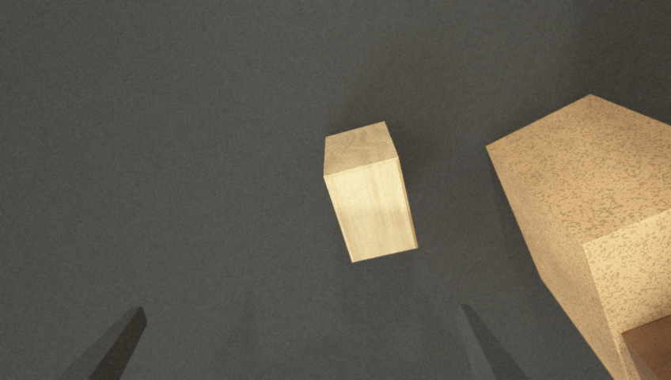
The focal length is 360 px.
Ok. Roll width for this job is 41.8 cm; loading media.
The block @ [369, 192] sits 17.1 cm from the camera.
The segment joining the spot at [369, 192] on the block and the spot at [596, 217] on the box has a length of 9 cm.
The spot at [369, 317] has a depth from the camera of 28.7 cm.
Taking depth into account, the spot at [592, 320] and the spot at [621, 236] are 7.1 cm apart.
